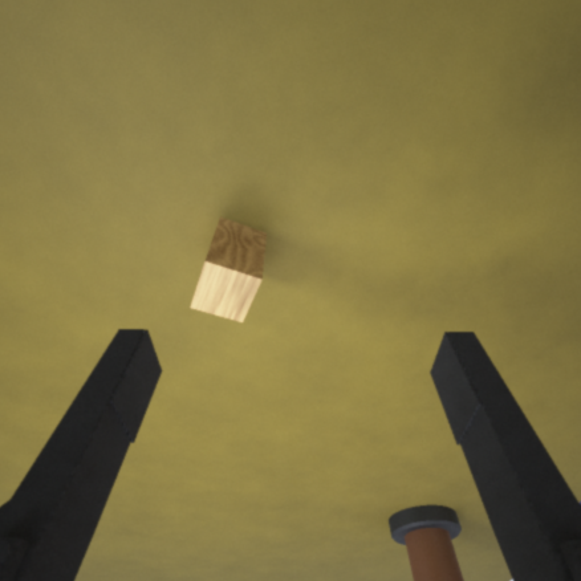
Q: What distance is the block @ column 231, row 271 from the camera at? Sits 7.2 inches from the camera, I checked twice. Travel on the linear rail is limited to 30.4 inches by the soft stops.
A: It's 7.2 inches away.
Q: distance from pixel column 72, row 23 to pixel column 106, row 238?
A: Straight line: 4.5 inches.
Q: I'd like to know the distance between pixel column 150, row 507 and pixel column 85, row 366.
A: It comes to 12.2 inches.
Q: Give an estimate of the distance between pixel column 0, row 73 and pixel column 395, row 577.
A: I get 39.5 inches.
